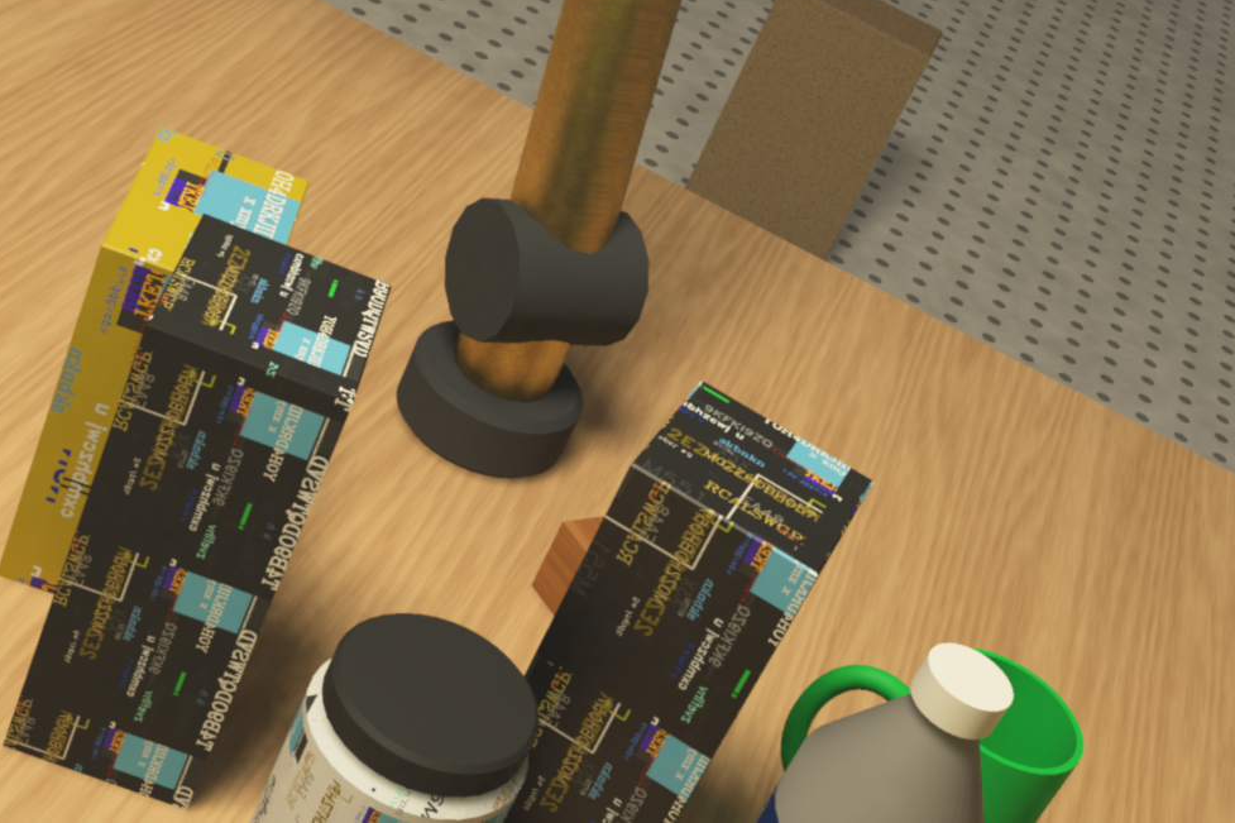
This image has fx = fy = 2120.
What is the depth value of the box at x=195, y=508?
The depth is 69.5 centimetres.
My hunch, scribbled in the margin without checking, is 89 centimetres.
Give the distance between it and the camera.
That's 69.5 centimetres.
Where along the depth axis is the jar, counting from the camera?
The jar sits about 68.2 centimetres away.
